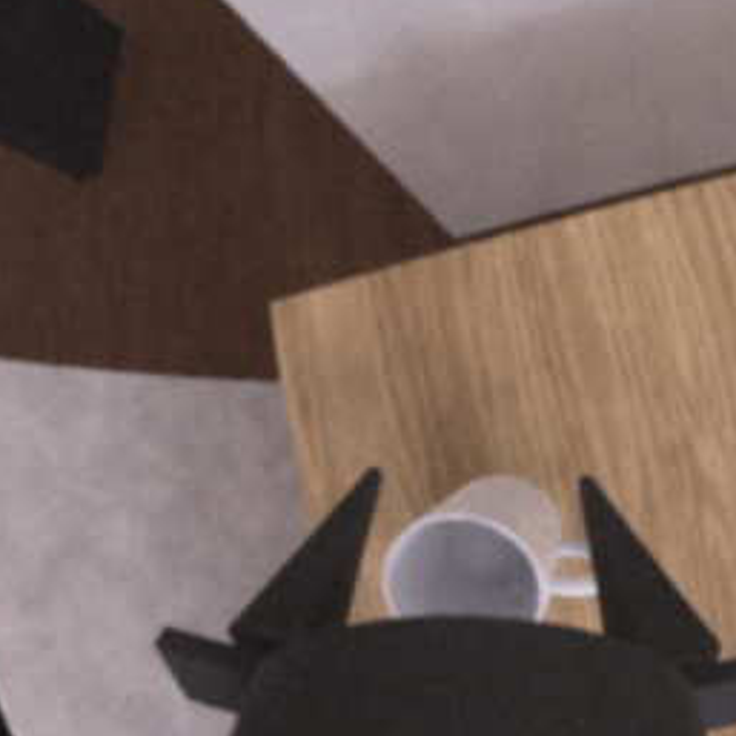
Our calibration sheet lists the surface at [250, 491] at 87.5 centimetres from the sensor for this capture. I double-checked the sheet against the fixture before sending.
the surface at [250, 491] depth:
87.5 centimetres
